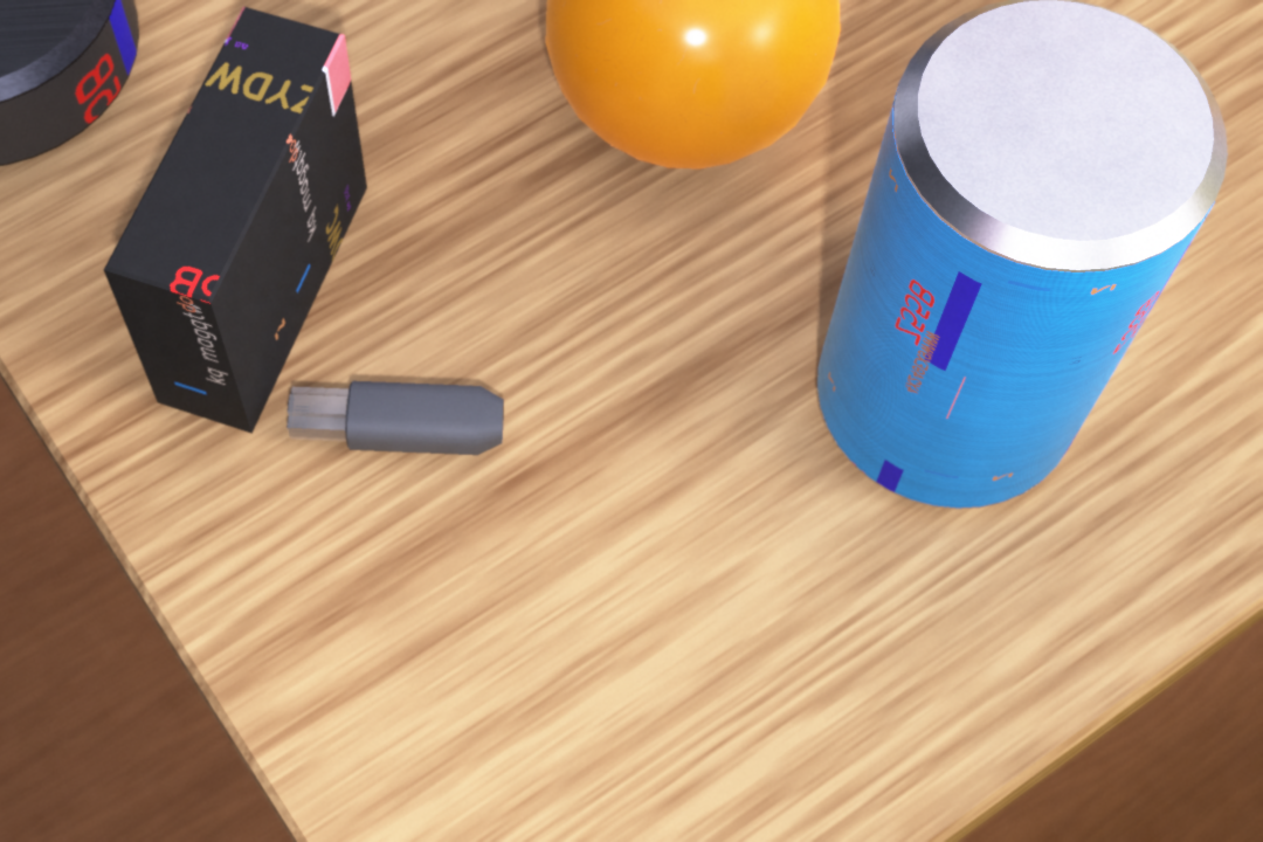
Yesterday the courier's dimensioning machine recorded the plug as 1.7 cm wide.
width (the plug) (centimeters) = 1.7
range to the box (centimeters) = 42
